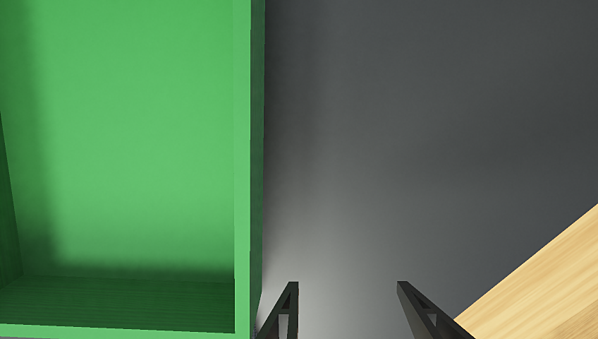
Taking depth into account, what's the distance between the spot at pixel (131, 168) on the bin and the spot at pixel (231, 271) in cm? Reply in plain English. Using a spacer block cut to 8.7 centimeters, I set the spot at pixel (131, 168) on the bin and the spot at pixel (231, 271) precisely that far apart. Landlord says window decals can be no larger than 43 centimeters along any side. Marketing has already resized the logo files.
I get 8.7 centimeters.

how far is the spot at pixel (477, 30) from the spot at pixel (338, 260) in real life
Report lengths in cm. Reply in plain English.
I get 15.4 centimeters.

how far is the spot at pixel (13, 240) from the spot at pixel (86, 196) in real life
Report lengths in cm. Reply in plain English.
5.4 centimeters

